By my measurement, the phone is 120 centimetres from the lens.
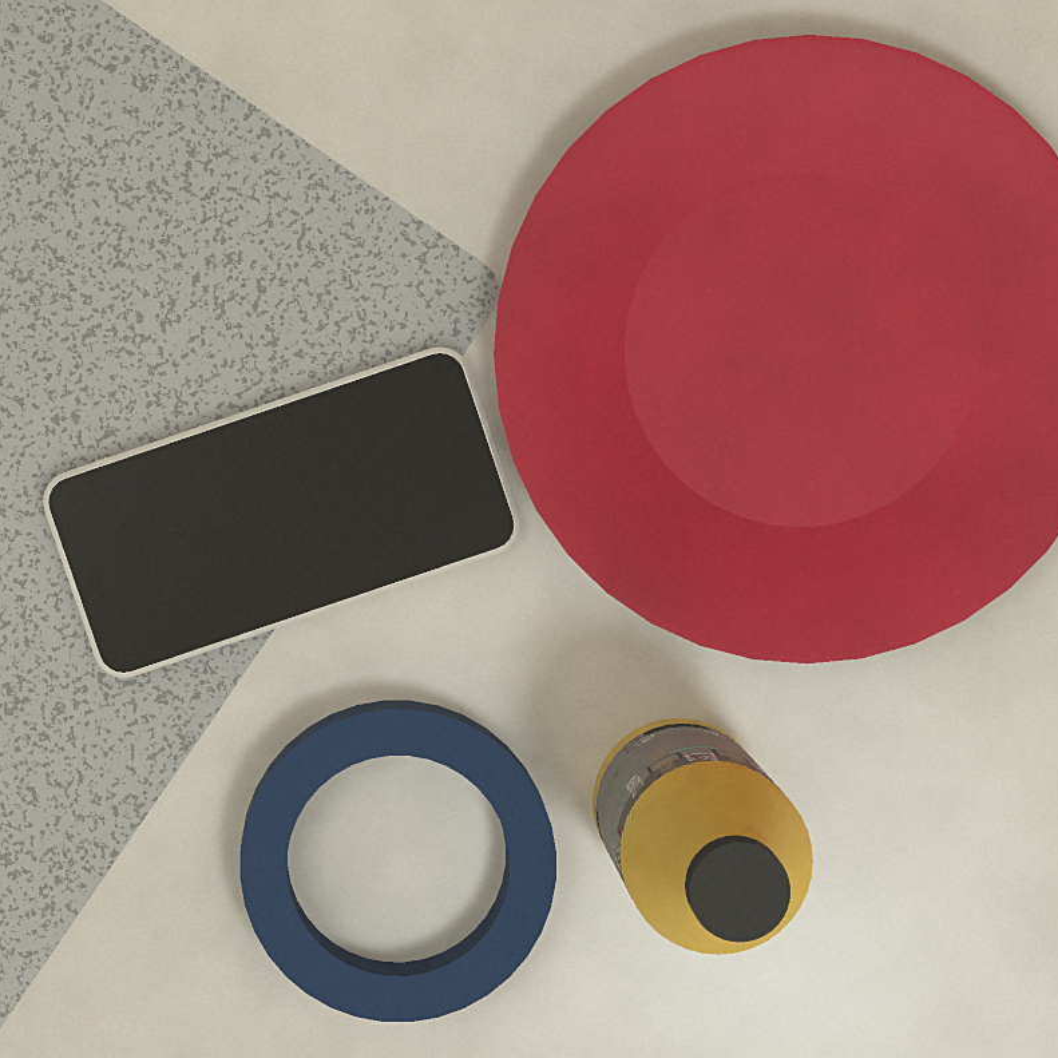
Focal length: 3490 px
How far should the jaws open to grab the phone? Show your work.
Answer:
Distance ≈ 120.0 cm (from the question)
Endpoints: (247, 411), (315, 614)
Size in pixels = sqrt((315 - 247)^2 + (614 - 411)^2) = 214 px
Physical size = distance * size in pixels / focal length = 120.0 * 214 / 3490 = 7.4 cm
